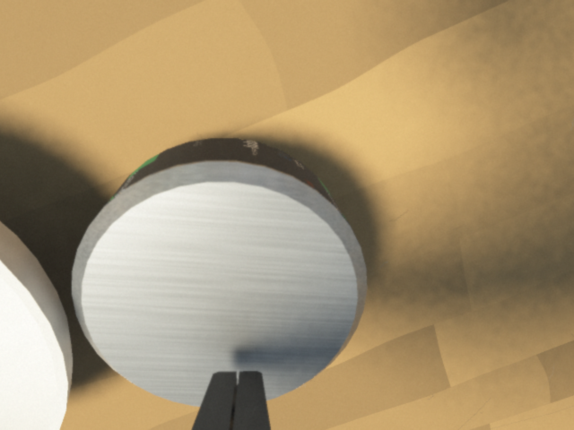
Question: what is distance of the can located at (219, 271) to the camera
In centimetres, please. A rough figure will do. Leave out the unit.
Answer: 10

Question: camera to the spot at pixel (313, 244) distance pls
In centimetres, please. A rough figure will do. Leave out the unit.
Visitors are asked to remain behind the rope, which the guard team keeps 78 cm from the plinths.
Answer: 10

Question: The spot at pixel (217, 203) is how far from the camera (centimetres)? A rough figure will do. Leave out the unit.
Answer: 10

